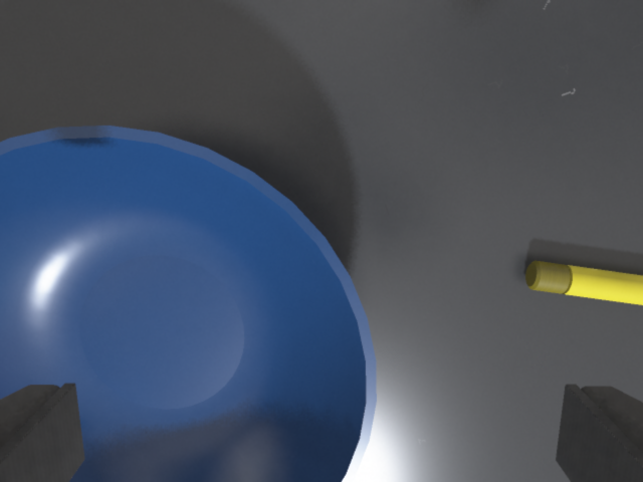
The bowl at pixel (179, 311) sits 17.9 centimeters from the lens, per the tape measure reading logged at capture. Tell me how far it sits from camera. 17.9 centimeters
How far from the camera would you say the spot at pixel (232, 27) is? 16.2 centimeters
